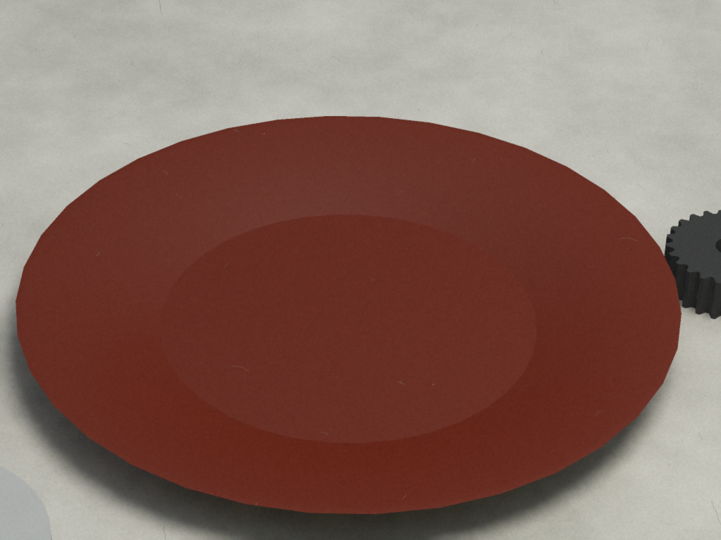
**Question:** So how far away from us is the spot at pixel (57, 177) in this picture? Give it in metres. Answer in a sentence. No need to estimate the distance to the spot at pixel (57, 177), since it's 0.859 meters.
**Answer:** The camera sees the spot at pixel (57, 177) at a depth of 0.859 meters.

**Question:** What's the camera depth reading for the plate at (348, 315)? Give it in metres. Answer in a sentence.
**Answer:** The camera sees the plate at (348, 315) at a depth of 0.78 meters.

